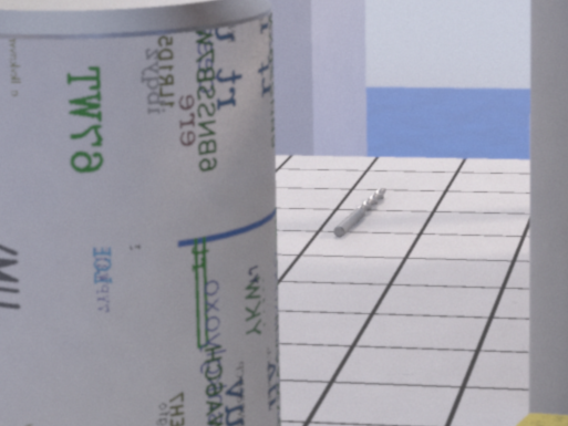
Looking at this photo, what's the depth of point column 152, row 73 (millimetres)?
433 millimetres
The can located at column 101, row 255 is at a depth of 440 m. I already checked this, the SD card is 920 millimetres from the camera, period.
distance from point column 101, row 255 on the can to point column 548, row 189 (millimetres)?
126 millimetres
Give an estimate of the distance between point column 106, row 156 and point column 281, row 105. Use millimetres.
1829 millimetres
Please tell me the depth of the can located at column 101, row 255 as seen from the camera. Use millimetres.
Roughly 438 millimetres. The 440 m figure must have the wrong number or unit.
